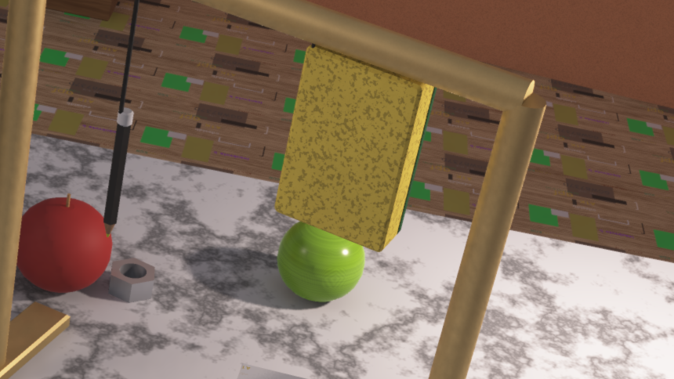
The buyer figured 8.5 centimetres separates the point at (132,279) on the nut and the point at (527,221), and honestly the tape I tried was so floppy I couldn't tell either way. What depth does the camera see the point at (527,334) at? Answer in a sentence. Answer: The range from the camera to the point at (527,334) is 123.5 centimetres.
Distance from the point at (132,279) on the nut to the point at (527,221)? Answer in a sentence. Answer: The vector from the point at (132,279) on the nut to the point at (527,221) has a length of 195.9 centimetres.
